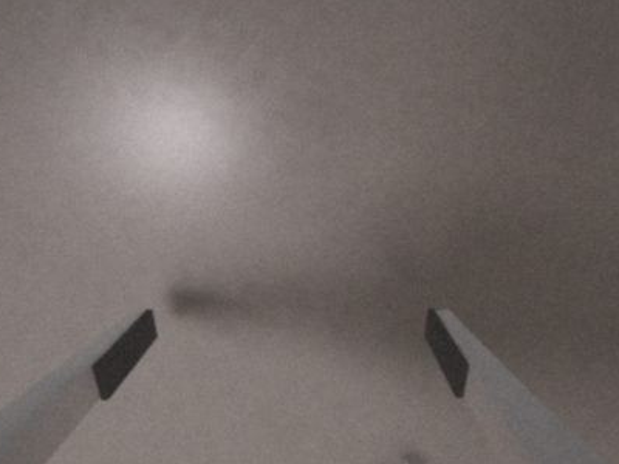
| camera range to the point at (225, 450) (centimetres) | 15 |
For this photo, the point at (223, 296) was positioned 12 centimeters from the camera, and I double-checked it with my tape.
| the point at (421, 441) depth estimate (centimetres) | 15 |
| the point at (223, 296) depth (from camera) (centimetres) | 12 |
